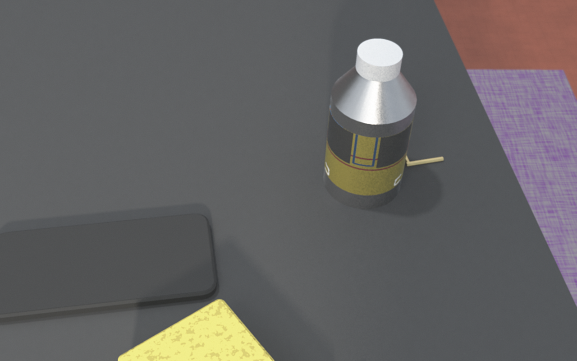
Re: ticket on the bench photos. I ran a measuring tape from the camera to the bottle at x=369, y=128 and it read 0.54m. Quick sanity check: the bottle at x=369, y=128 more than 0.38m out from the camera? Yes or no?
Yes.
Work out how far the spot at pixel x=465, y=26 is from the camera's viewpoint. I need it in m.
1.847m.
